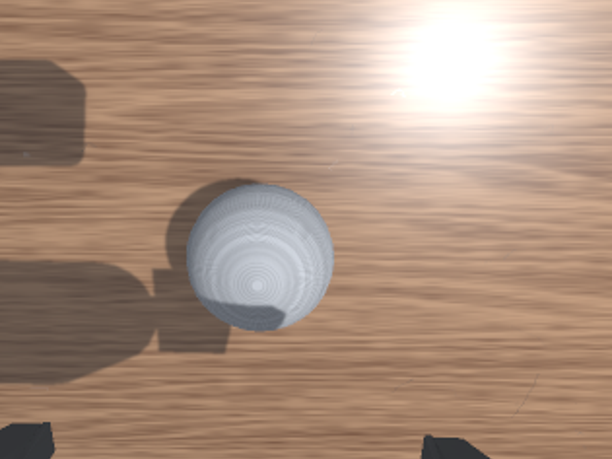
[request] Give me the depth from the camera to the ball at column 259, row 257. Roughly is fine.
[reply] Approximately 19 cm.
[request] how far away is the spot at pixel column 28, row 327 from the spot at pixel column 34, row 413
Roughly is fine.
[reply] I get 6 cm.
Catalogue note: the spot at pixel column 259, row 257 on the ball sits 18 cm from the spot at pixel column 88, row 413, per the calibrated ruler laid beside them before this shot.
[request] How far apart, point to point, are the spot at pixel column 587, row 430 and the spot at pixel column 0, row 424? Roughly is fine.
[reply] I get 37 cm.
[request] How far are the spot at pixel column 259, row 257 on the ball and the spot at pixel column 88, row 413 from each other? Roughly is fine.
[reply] Straight line: 18 cm.
